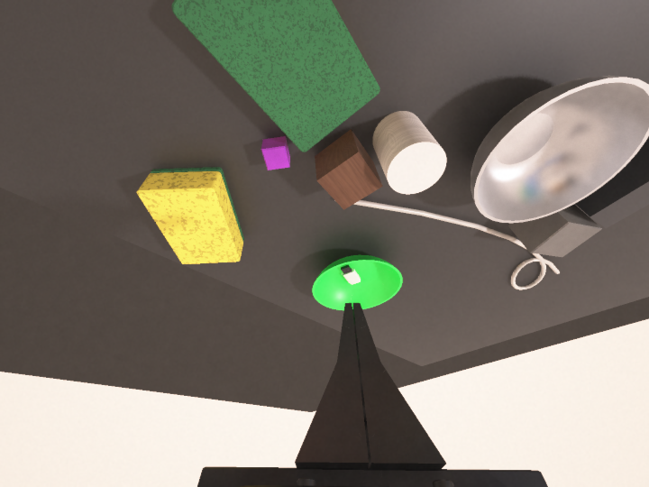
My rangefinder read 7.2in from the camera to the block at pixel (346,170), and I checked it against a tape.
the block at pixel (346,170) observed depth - 7.2in
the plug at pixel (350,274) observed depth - 12.6in
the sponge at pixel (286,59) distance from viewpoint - 5.7in
